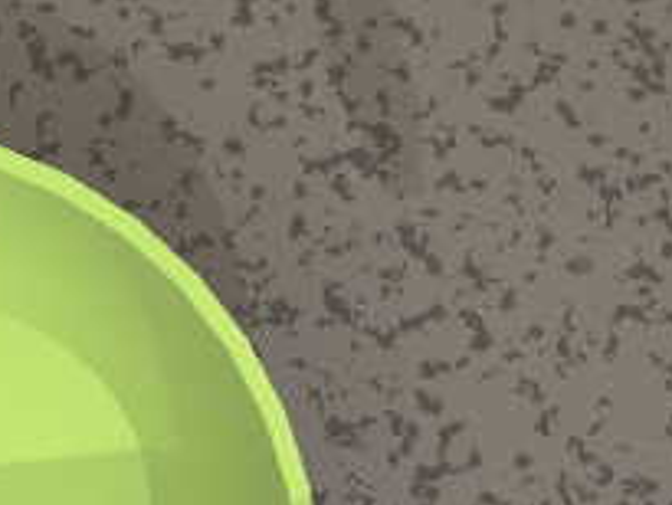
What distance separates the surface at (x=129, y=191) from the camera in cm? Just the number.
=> 17.1
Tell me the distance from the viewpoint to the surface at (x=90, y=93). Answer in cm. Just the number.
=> 17
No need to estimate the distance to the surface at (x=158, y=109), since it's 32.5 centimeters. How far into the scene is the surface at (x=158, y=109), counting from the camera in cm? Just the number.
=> 32.5
